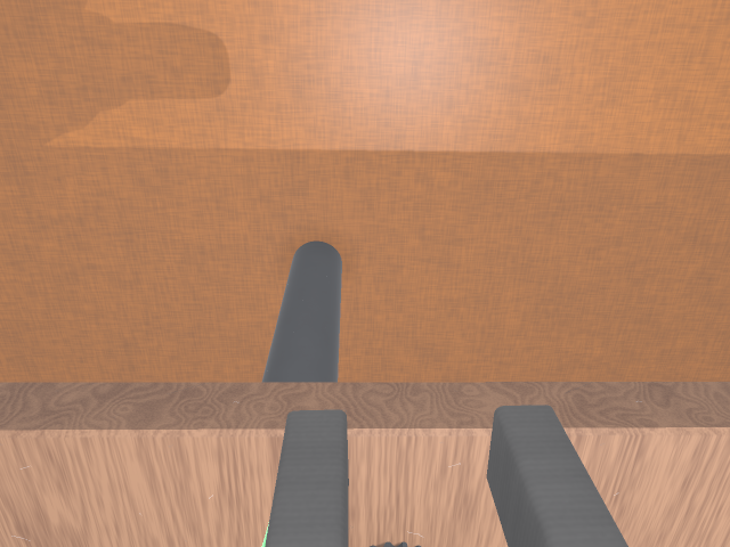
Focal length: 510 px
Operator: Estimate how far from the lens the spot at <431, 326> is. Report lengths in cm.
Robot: Depth: 98.8 cm.
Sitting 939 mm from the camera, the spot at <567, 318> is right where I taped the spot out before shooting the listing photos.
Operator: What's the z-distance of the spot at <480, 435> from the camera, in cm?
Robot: Depth: 17 cm.
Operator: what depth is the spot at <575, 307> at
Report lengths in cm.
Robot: 92.9 cm from the camera.
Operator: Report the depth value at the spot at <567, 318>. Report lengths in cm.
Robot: I'll go with the given 93.9 cm.
